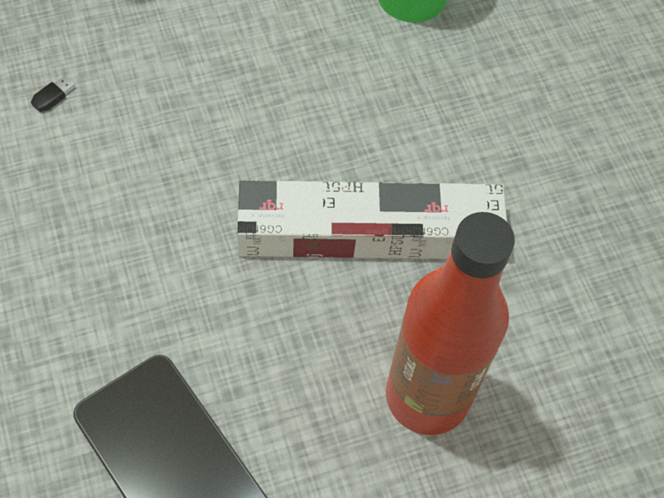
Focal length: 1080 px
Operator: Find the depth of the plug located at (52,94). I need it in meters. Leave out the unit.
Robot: 0.846
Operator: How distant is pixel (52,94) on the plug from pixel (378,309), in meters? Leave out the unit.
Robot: 0.311
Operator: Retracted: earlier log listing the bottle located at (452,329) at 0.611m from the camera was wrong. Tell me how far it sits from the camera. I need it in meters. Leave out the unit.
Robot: 0.602
